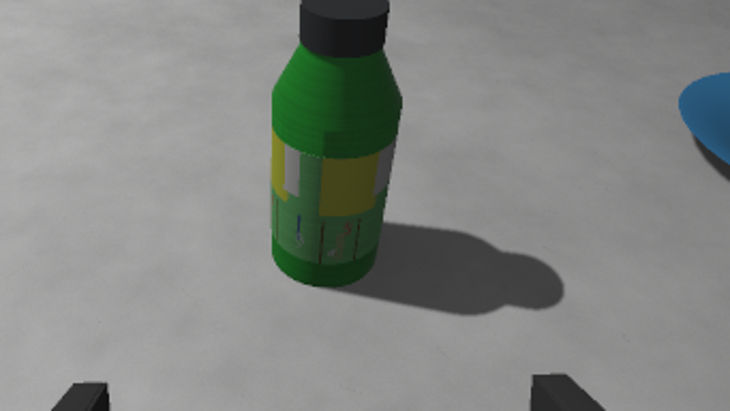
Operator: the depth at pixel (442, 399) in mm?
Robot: 218
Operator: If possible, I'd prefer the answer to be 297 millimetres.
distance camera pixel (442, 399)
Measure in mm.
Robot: 218
